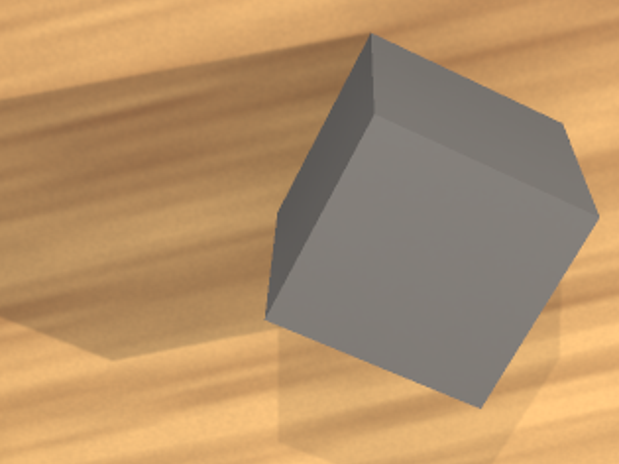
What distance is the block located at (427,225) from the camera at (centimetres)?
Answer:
15.4 centimetres.
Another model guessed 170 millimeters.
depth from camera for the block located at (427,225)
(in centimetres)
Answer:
15.4 centimetres.
